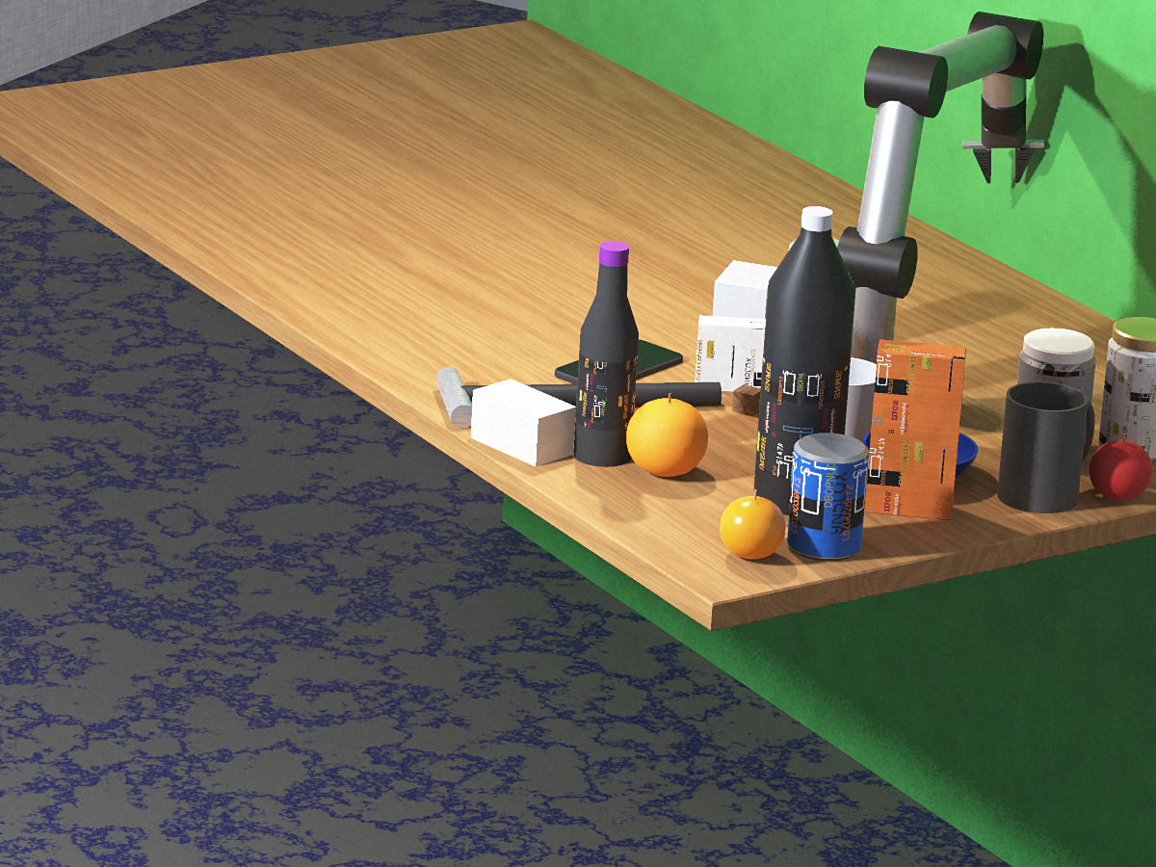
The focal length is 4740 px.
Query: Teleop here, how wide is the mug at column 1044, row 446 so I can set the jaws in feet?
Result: The mug at column 1044, row 446: about 0.3 ft.
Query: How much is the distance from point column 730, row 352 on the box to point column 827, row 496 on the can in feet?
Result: About 1.5 ft.
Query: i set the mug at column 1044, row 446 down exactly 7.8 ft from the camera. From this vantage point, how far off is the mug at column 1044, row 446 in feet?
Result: 7.8 ft.
